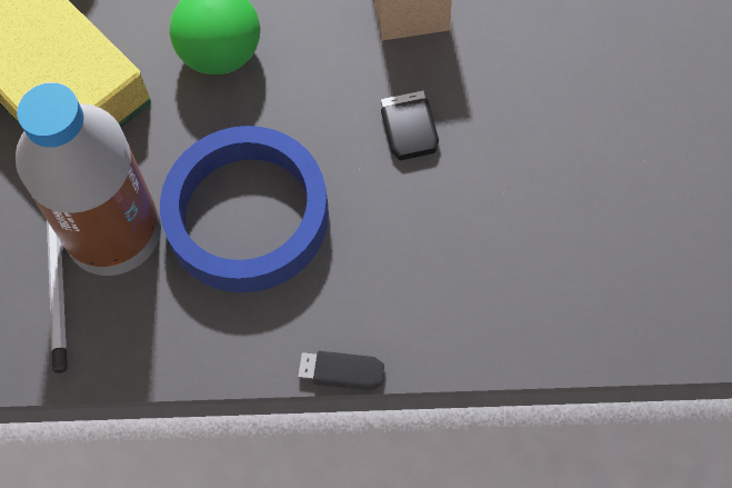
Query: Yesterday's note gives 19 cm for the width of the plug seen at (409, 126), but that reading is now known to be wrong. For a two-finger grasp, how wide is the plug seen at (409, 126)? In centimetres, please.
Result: 3 cm
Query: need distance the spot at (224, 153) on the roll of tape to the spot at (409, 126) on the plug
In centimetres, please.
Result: 11.5 cm
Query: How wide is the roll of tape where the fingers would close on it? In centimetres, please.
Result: 9.8 cm
